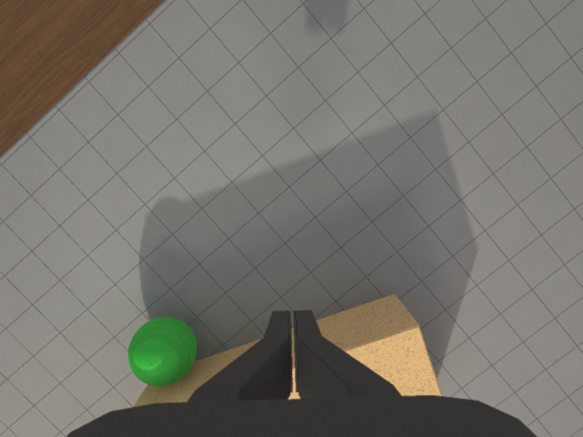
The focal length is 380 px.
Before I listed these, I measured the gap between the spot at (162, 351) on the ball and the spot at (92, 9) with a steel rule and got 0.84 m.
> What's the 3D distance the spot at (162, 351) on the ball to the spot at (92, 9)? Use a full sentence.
As the crow flies, the spot at (162, 351) on the ball to the spot at (92, 9) is 0.84 m.
